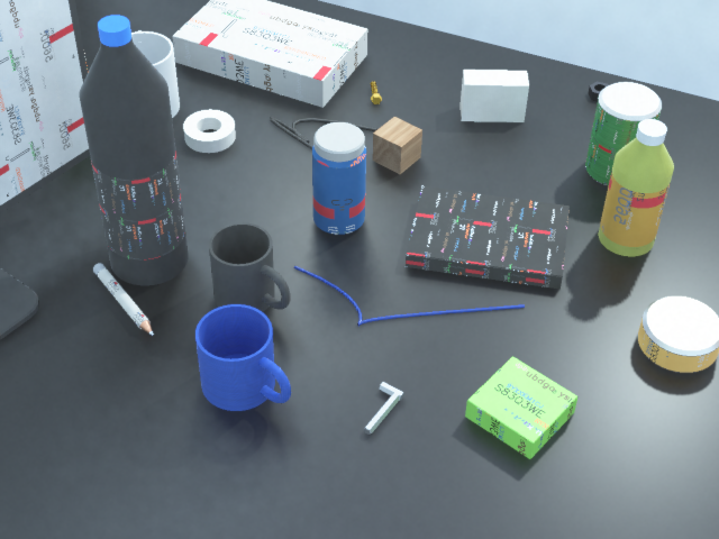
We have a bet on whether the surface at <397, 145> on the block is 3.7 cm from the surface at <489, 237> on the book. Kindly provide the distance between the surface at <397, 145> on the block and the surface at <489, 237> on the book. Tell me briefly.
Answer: Looks like 17.3 cm.
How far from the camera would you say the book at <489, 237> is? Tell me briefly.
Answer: About 134.3 cm.
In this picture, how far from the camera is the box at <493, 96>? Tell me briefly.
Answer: 149.8 cm from the camera.
